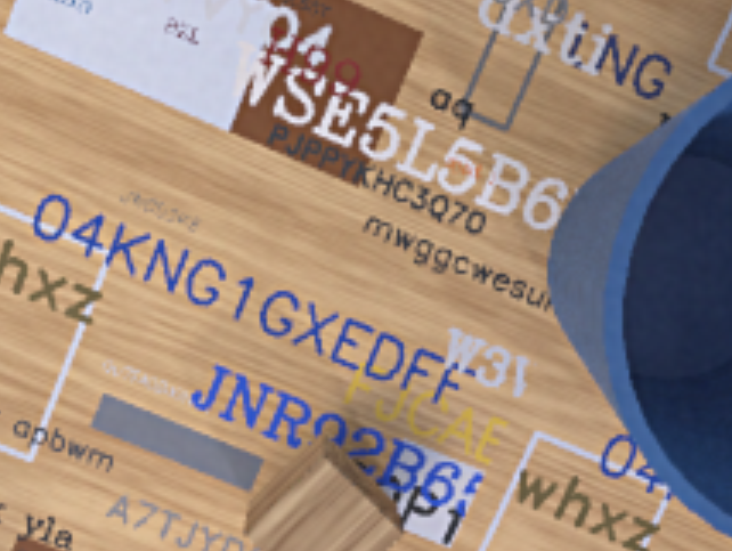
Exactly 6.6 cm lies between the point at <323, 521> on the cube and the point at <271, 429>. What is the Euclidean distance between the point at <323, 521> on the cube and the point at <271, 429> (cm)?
6.6 cm
